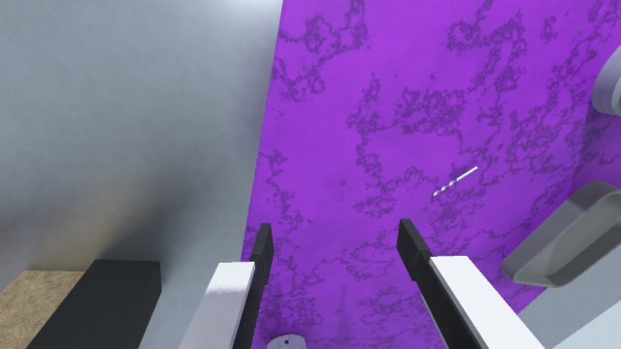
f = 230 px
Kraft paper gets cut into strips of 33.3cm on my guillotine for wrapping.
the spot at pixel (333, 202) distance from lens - 25.9cm
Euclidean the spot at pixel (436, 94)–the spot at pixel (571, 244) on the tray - 42.5cm
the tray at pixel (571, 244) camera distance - 39.2cm
